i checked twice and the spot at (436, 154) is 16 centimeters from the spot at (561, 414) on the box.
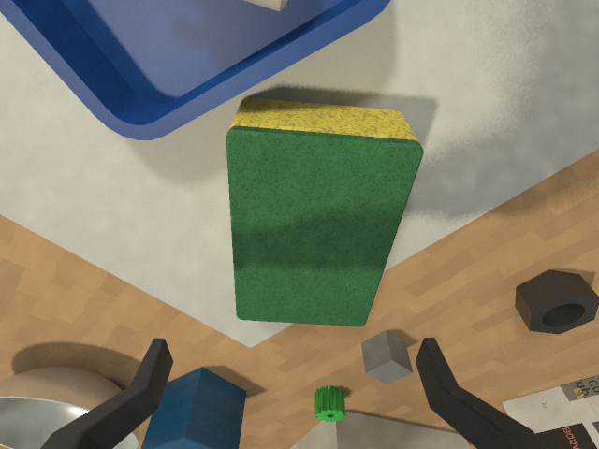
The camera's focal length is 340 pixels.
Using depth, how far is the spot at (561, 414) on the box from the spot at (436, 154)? Taking depth into account, the spot at (561, 414) on the box and the spot at (436, 154) are 16 centimeters apart.
